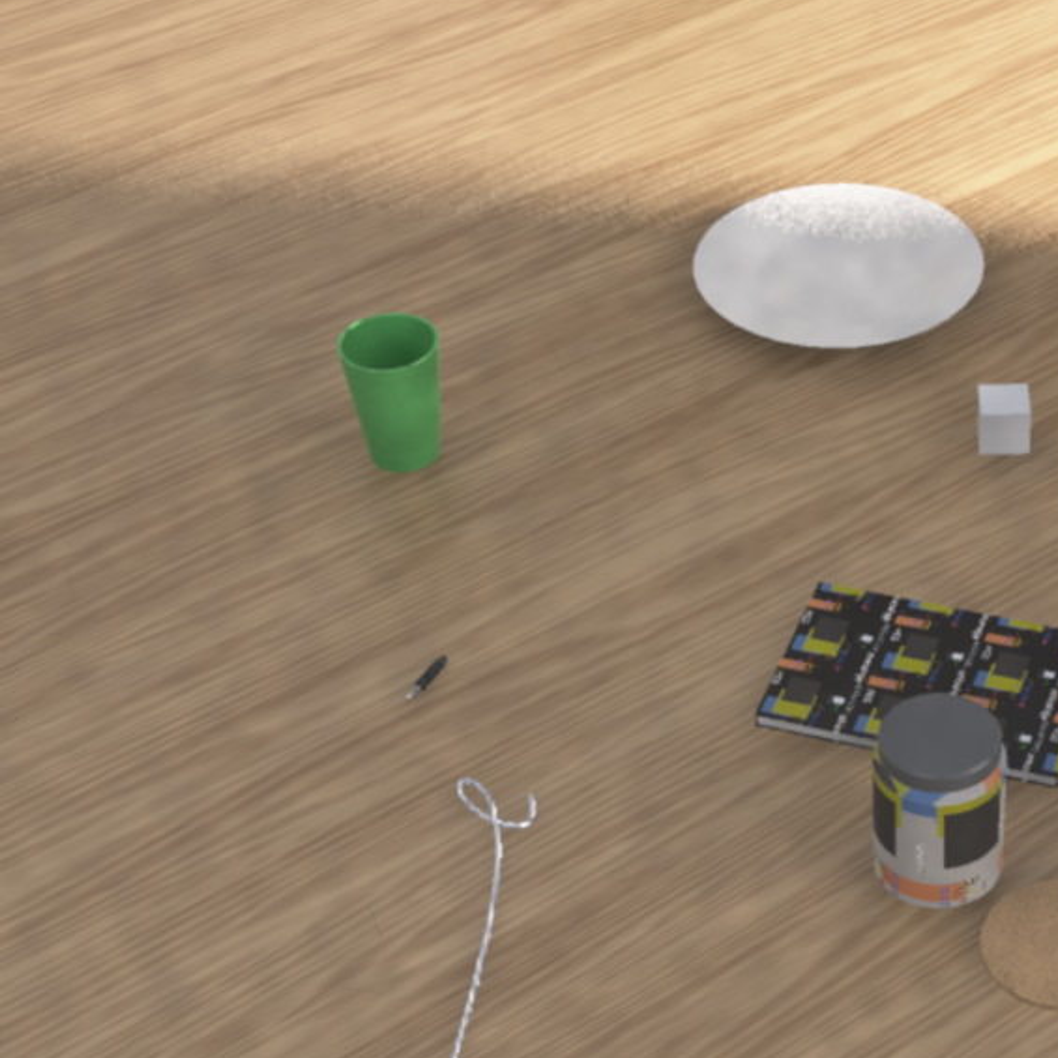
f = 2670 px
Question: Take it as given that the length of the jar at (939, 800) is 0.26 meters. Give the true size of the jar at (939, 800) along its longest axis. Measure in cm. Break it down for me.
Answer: True size = 26.0 cm (from the question)
Answer: 26.0 cm
